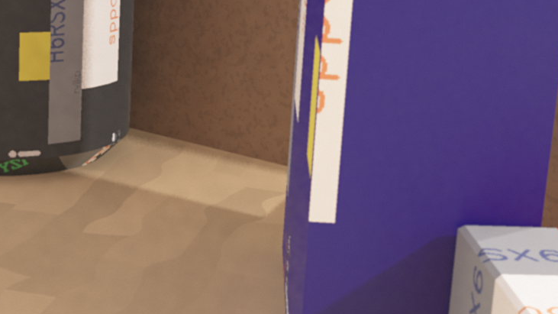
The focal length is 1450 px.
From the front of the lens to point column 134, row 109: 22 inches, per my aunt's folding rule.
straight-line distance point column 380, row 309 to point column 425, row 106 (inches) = 1.7
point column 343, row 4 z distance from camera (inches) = 11.1
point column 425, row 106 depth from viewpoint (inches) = 11.4
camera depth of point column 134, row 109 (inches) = 22
